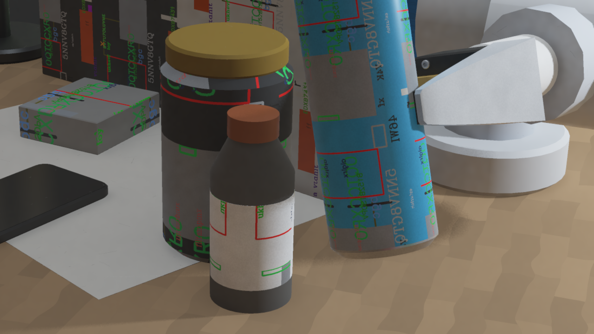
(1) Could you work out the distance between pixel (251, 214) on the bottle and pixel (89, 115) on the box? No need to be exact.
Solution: 12 inches
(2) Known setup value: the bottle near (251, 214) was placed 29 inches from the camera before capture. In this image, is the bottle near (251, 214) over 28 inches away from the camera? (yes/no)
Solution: Yes
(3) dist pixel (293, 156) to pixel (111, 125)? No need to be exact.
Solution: 7 inches
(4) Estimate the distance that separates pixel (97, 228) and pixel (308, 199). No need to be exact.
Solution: 6 inches
